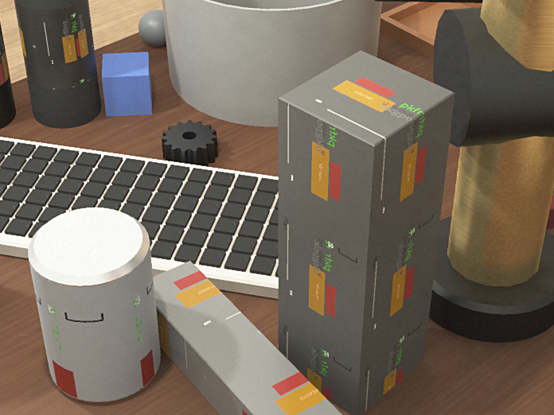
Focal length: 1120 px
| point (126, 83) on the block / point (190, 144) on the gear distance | 9.5 cm |
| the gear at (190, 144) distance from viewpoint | 93.1 cm |
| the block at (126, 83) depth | 98.2 cm |
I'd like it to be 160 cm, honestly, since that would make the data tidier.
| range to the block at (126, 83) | 98.2 cm |
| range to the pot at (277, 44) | 93.5 cm |
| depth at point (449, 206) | 89.8 cm |
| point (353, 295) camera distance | 66.2 cm |
